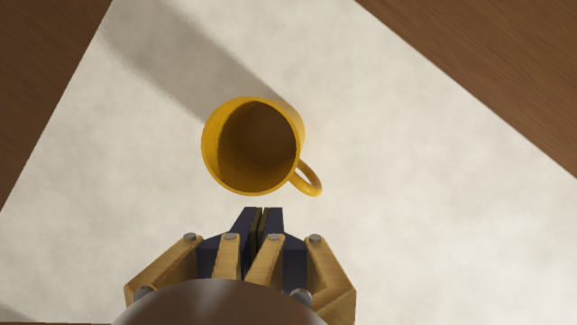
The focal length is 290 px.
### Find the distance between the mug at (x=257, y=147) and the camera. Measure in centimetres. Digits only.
34.1

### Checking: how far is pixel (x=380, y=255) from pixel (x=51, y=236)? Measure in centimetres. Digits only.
43.4

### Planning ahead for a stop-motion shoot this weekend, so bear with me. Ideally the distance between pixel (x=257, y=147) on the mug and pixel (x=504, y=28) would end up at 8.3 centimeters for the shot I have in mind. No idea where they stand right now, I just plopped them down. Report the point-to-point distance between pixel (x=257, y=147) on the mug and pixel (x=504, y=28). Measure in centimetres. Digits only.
106.7

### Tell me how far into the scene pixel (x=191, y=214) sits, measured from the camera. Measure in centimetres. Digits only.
37

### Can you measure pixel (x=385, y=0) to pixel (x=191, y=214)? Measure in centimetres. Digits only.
97.5

